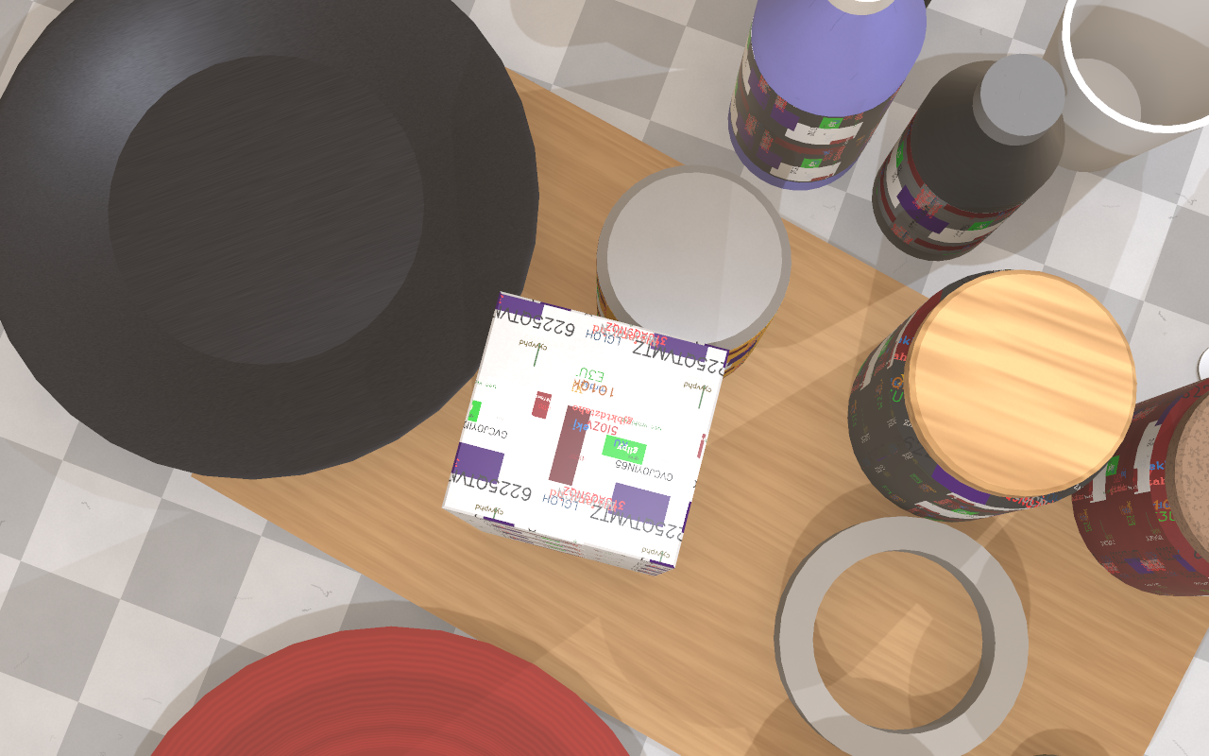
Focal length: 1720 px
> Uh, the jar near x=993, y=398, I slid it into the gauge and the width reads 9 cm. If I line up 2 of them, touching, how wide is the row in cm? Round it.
18
